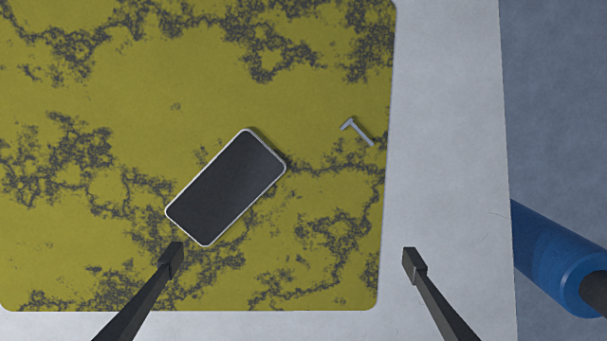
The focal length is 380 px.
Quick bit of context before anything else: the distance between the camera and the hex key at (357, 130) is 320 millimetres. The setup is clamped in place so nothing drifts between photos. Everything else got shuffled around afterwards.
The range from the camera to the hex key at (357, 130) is 320 millimetres.
